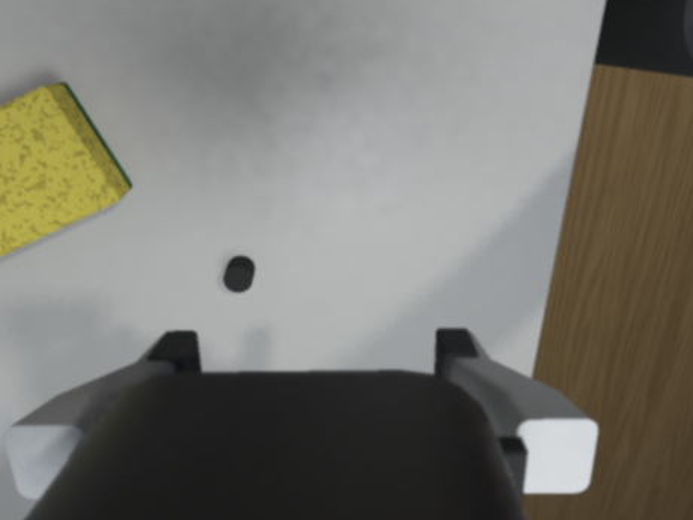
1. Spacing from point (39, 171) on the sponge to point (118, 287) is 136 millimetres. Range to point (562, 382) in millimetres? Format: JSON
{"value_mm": 2010}
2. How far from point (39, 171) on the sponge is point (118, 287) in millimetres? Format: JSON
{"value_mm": 136}
